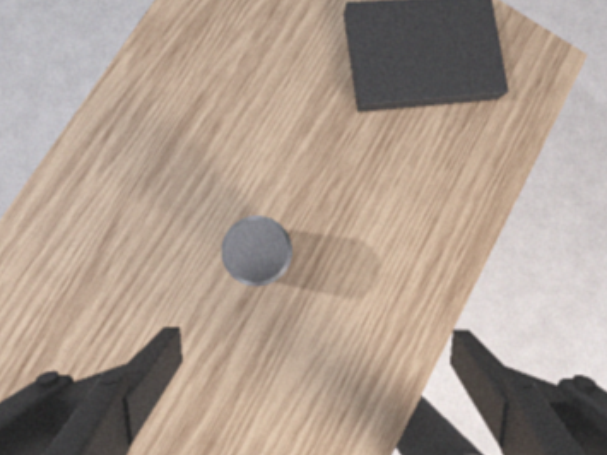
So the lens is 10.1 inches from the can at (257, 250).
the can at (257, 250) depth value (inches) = 10.1
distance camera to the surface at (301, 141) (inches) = 14.1
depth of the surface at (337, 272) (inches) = 13.8
